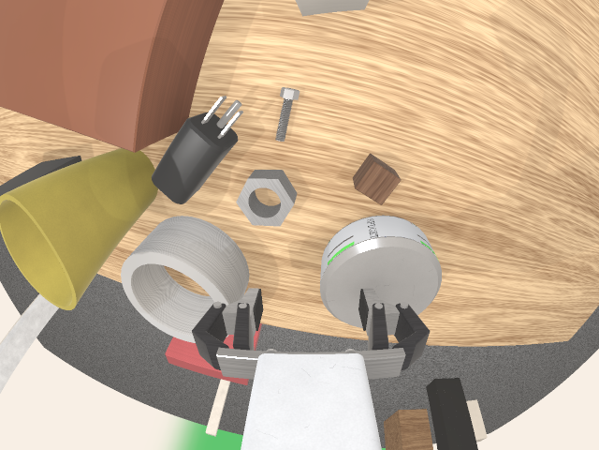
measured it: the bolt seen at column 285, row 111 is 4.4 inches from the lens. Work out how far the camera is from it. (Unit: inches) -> 4.4 inches
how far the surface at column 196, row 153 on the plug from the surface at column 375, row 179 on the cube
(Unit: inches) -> 3 inches
